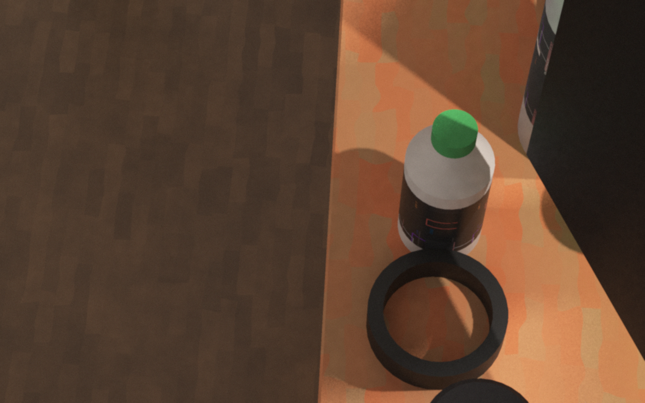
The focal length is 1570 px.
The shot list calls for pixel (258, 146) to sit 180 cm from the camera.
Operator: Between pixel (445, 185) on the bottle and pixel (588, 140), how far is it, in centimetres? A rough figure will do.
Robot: approx. 16 cm
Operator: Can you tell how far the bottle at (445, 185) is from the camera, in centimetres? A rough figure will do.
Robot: approx. 104 cm
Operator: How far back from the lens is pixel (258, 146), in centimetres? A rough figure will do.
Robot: approx. 227 cm
